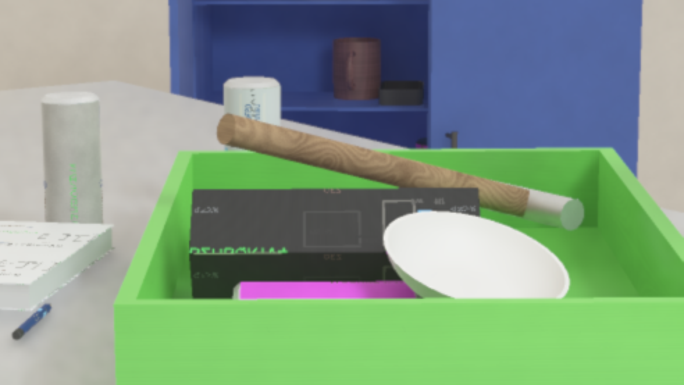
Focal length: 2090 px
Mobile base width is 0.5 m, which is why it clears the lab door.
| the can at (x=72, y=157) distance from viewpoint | 1.9 m |
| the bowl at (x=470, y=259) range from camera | 1.5 m |
